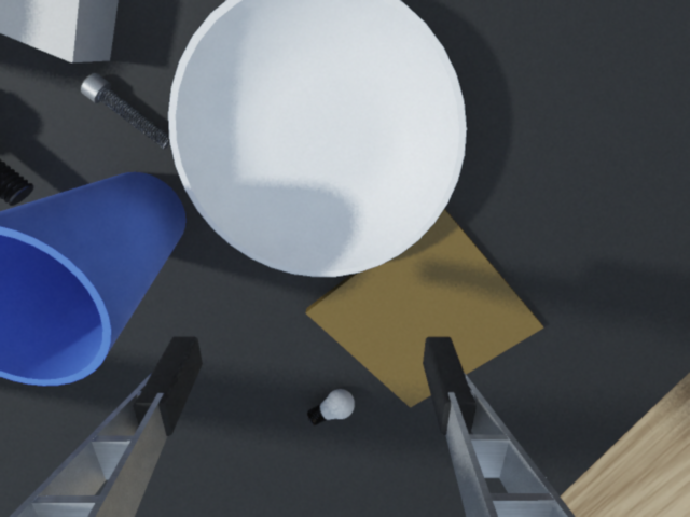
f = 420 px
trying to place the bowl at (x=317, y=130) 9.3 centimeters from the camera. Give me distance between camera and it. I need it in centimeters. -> Around 21.8 centimeters.
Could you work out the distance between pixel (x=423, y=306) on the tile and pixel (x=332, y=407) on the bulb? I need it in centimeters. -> Around 9.5 centimeters.
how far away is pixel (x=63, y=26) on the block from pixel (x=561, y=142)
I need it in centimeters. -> Around 23.8 centimeters.
